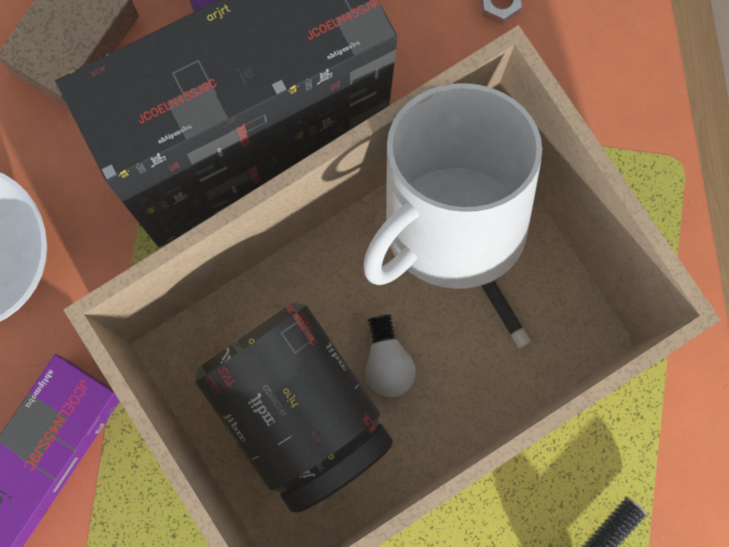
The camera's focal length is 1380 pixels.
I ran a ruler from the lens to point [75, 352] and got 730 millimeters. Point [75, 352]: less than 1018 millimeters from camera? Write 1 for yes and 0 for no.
1
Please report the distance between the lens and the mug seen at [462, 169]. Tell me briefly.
671 millimeters from the camera.
